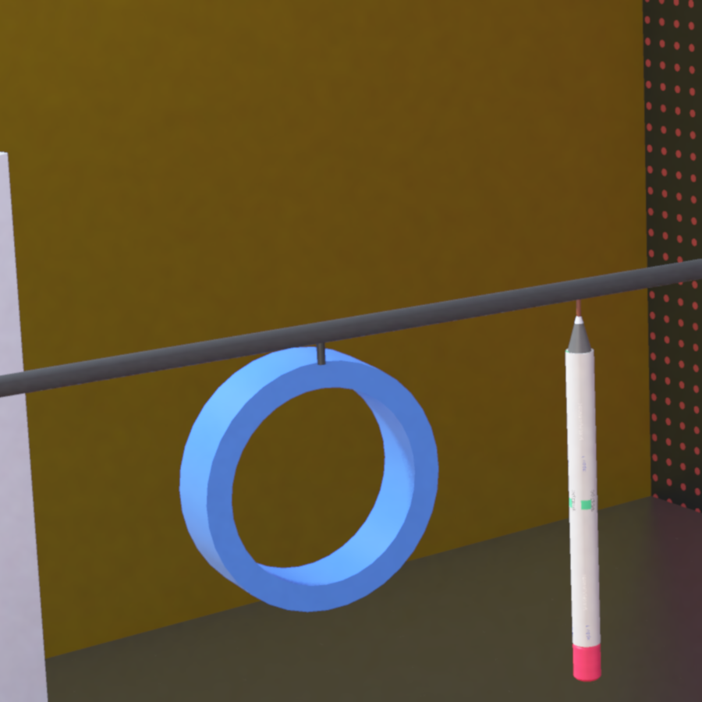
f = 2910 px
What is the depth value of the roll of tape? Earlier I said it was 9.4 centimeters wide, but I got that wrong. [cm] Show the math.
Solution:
Actual size: about 9.9 cm
Endpoints: (199, 415), (418, 541)
Size in pixels = sqrt((418 - 199)^2 + (541 - 415)^2) = 253 px
Distance from the camera = focal length * actual size / size in pixels = 2910 * 9.9 / 253 = 113.9 cm
